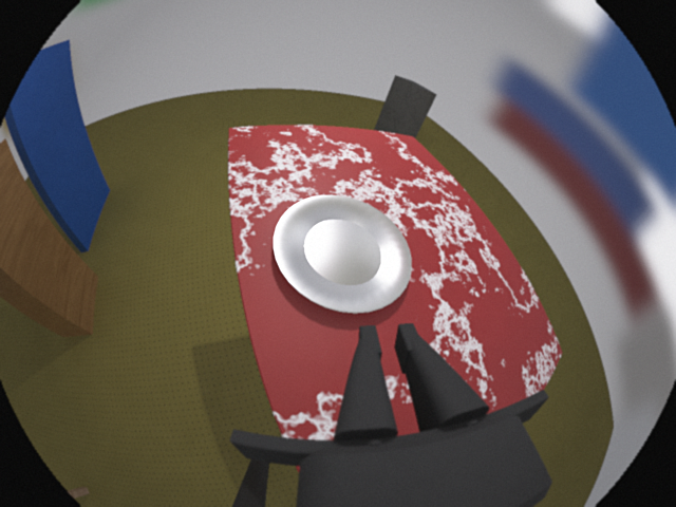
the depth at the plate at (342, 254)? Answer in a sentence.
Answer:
Measured from the camera, the plate at (342, 254) is 345mm away.
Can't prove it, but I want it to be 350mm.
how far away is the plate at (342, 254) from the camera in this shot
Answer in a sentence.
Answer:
The distance between the lens and the plate at (342, 254) is 345mm.
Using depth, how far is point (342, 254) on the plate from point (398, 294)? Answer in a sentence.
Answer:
A string stretched from point (342, 254) on the plate to point (398, 294) would measure 104mm.
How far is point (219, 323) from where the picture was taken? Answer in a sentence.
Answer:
Point (219, 323) sits 1056mm from the camera.
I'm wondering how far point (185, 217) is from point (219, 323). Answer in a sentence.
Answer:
The 3D distance between point (219, 323) and point (185, 217) comes to 865mm.
